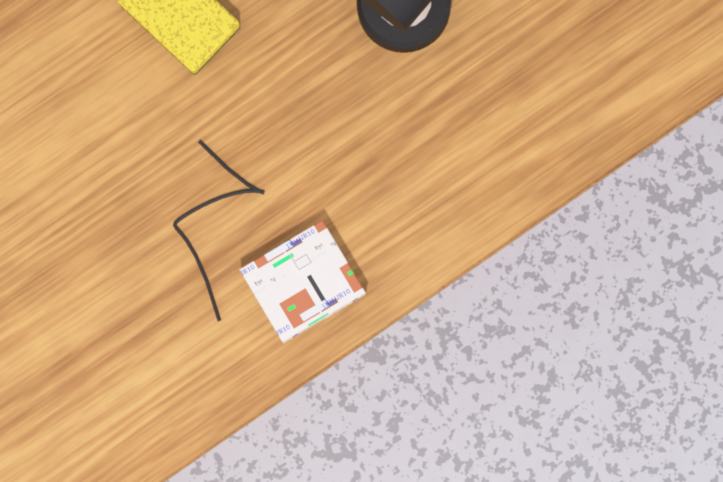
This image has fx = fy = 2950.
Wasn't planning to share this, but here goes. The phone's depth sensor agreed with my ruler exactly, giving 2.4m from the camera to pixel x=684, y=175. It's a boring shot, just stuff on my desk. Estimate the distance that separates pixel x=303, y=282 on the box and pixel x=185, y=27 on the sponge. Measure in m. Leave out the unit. 0.18
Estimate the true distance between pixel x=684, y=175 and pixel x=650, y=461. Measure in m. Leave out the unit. 0.23
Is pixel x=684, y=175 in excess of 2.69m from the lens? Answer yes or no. no
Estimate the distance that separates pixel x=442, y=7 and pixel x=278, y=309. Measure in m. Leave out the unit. 0.22
